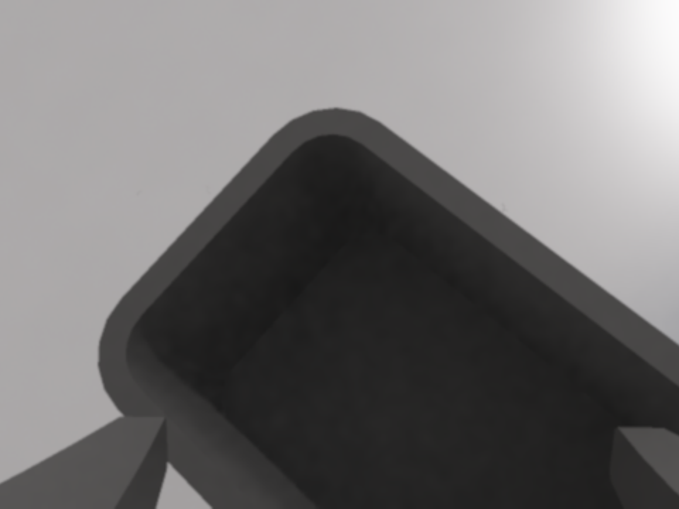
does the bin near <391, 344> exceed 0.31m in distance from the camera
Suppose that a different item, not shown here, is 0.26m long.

No.

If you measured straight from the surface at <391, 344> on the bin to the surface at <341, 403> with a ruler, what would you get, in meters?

0.02m.

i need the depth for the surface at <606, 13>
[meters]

0.24m.

